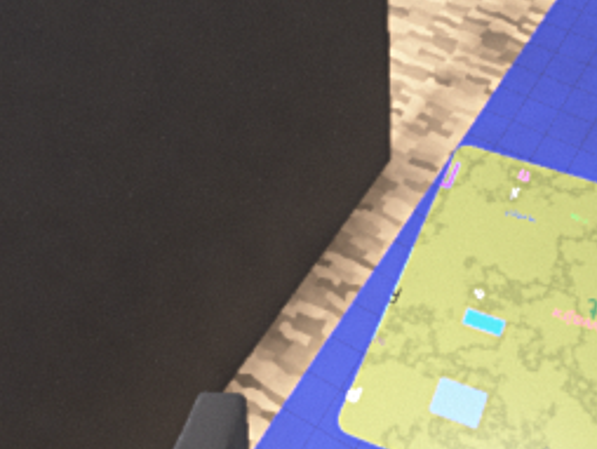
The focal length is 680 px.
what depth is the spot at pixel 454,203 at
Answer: 462 mm.
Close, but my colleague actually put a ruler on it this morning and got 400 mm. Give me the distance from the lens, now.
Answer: 400 mm.
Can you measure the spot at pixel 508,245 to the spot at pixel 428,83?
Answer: 897 mm.
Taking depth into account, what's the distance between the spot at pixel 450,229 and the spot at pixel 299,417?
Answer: 139 mm.
